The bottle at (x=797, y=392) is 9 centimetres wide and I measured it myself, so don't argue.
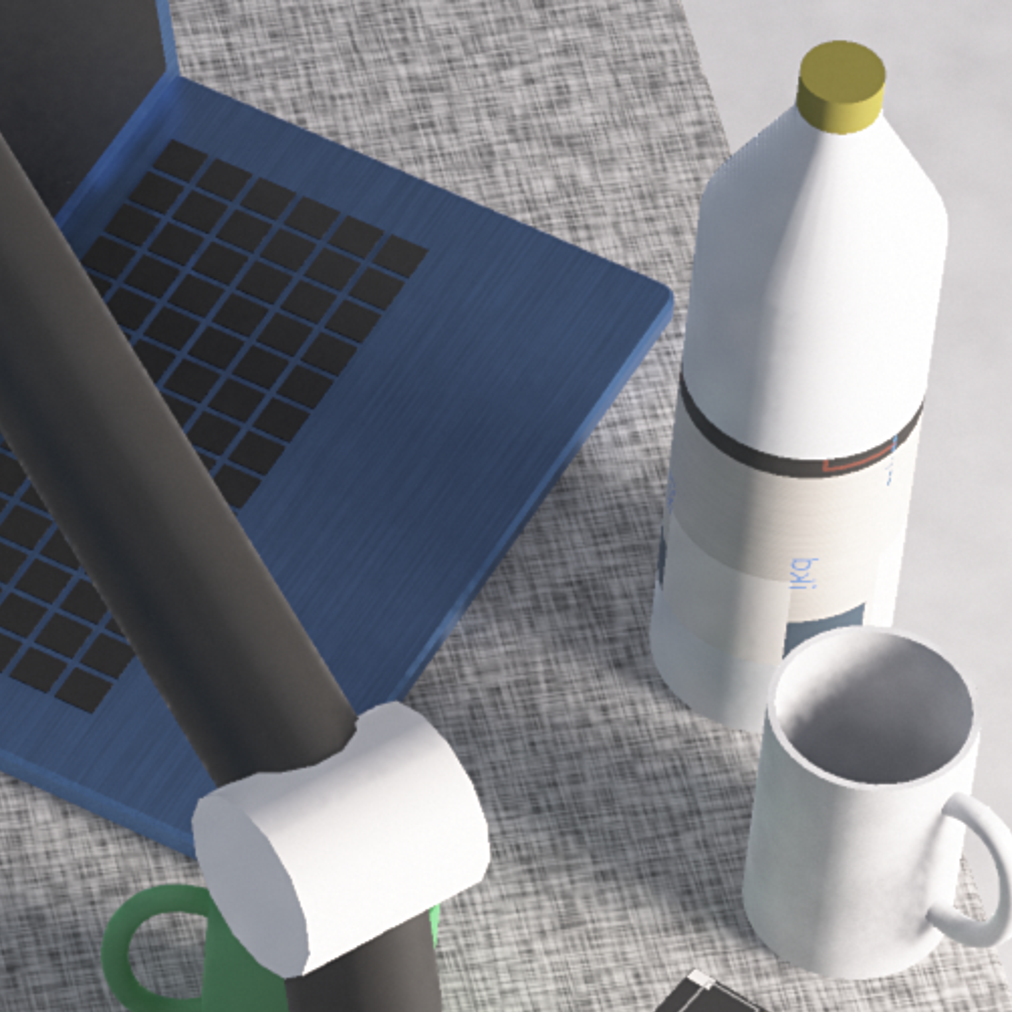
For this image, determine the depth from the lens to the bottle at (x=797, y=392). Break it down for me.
Actual span ≈ 9.0 cm (your figure)
Opposite edges: (681, 369), (922, 403)
Span in the image = √((922 − 681)² + (403 − 369)²) = 243 px
Focal length ≈ 11120 px
Depth = focal length × actual span ÷ span in the image = 11120 × 9.0 ÷ 243 = 411.9 cm
